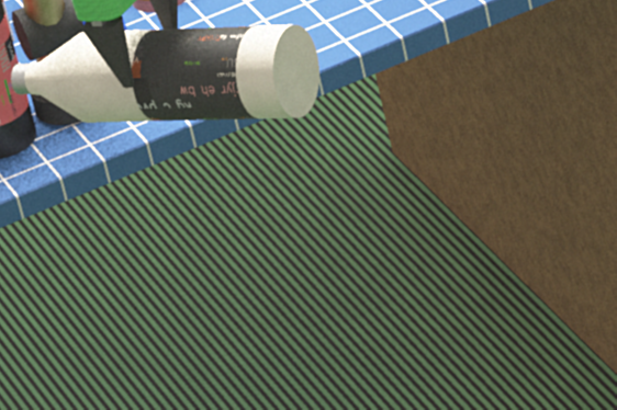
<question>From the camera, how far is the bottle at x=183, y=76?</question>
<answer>4.35 meters.</answer>
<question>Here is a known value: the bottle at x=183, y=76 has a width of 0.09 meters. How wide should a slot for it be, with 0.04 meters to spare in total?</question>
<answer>0.13 meters.</answer>
